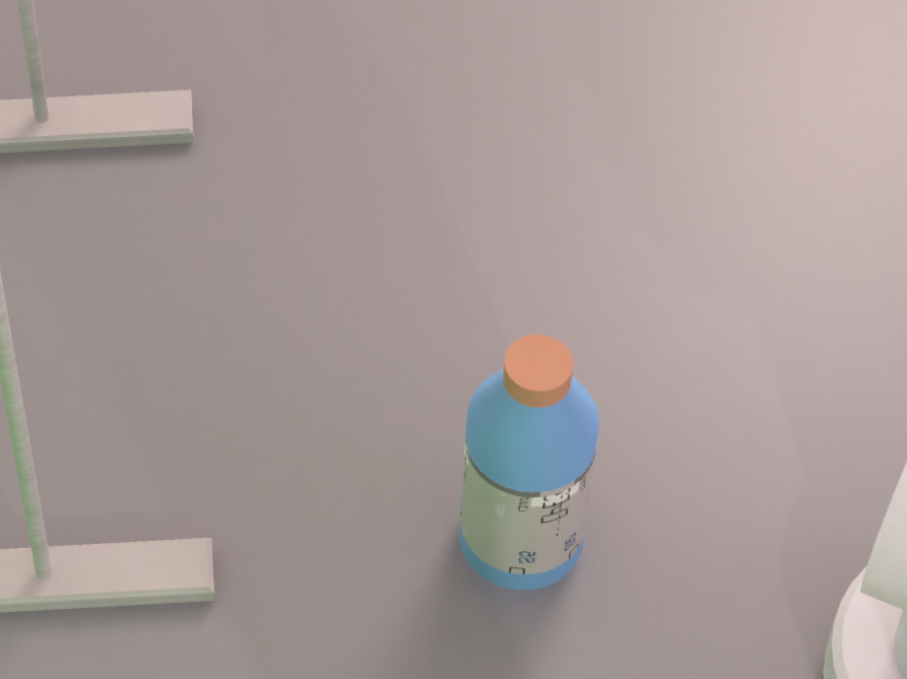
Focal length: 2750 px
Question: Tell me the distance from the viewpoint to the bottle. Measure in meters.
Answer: 1.2

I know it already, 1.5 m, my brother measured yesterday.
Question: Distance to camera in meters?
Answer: 1.5

